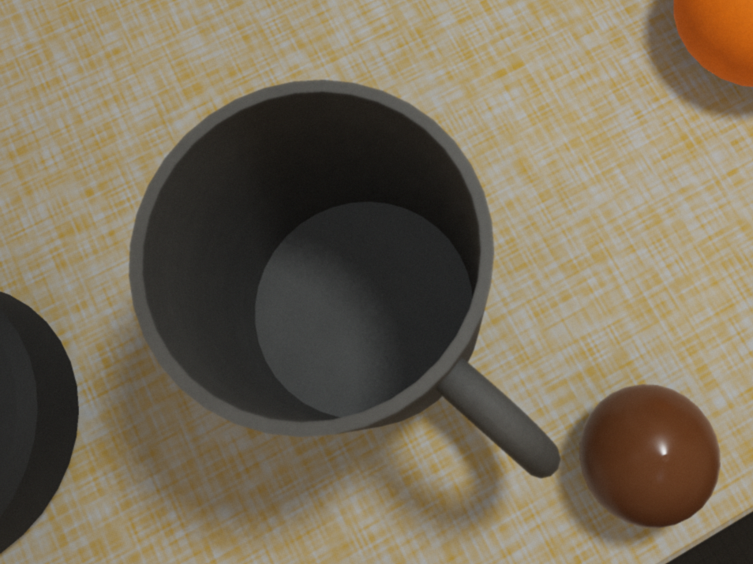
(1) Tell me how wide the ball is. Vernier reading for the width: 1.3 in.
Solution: 1.3 in wide.
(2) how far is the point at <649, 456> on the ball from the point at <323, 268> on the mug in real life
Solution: Straight line: 4 in.
